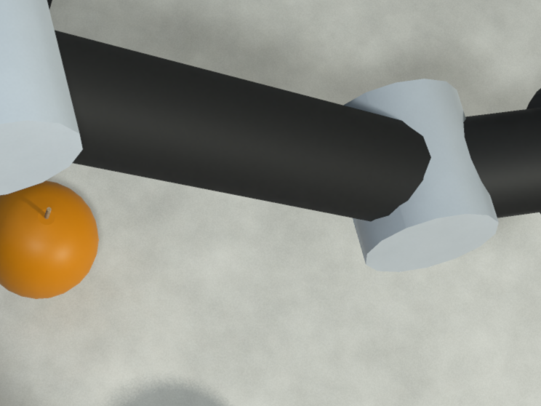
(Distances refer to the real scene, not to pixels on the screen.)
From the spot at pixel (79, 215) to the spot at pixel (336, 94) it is 21 centimeters.
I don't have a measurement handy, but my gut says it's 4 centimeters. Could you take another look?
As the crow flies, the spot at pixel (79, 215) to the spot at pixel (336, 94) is 21 centimeters.
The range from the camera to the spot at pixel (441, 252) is 106 centimeters.
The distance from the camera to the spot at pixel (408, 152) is 101 centimeters.
